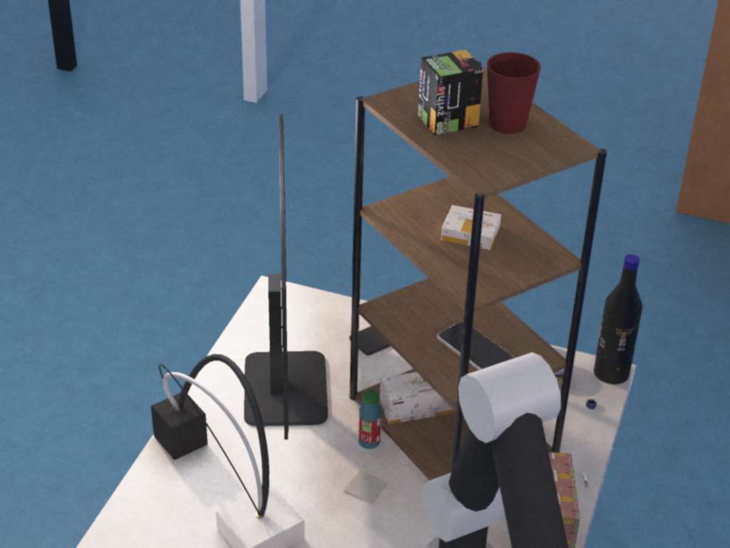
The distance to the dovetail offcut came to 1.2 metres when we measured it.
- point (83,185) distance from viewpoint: 5 metres
